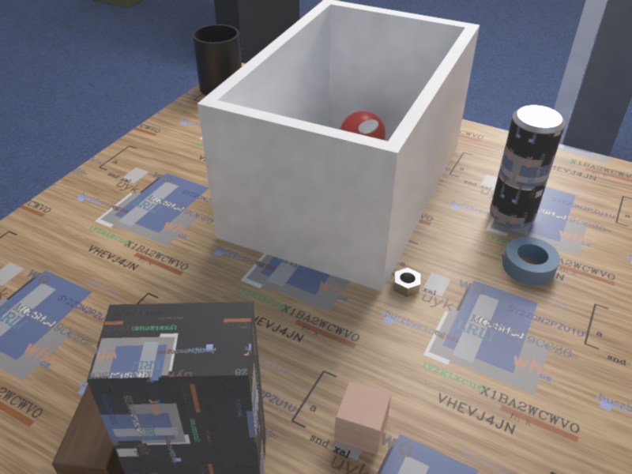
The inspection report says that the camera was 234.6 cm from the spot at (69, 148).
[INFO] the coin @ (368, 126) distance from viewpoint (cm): 76
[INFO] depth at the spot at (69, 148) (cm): 234.6
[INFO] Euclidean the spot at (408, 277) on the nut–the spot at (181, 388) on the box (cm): 33.7
